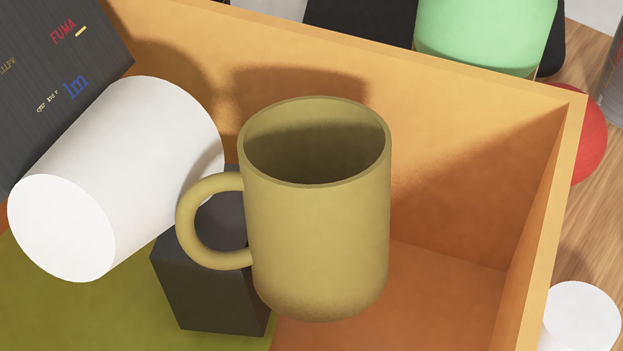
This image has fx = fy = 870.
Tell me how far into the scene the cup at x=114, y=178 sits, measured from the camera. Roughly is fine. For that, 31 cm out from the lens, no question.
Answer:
31 cm
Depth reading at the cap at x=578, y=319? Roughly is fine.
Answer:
41 cm
